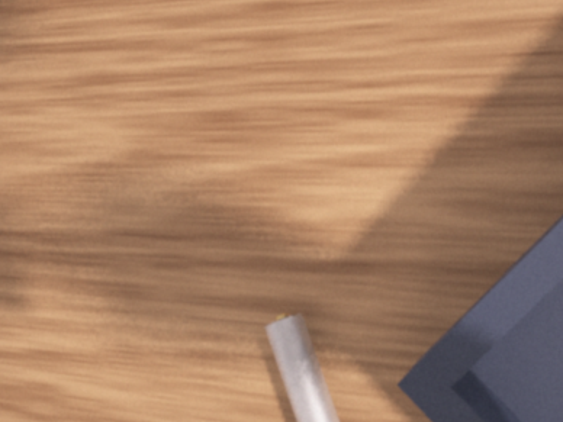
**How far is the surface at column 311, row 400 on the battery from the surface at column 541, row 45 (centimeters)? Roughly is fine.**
Estimated: 11 centimeters.

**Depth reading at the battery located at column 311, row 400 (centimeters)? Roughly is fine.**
The depth is 15 centimeters.

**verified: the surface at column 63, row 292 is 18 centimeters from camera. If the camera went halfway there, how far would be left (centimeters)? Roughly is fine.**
It works out to 9 centimeters.

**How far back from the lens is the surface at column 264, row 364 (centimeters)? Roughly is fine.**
Depth: 15 centimeters.

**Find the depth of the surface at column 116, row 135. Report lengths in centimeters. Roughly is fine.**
The camera is 18 centimeters from the surface at column 116, row 135.

